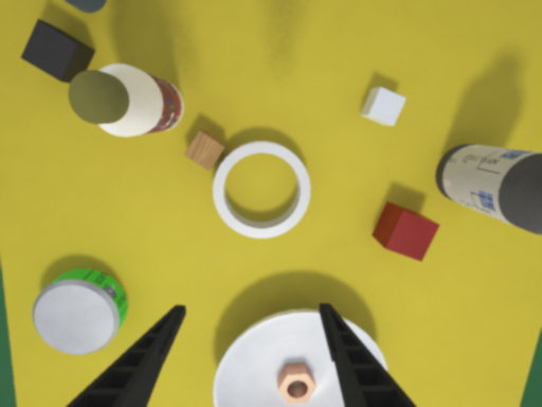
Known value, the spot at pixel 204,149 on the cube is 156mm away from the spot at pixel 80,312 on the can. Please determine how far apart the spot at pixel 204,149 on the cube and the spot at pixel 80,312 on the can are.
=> 156mm, as you mentioned.
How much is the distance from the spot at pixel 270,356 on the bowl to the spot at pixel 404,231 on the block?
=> Straight line: 161mm.
